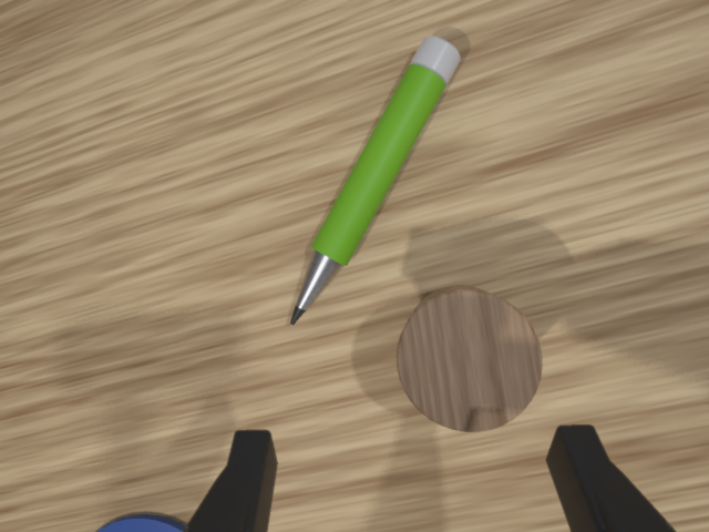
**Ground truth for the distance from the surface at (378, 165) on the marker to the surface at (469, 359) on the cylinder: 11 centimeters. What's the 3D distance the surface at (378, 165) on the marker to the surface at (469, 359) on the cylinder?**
11 centimeters

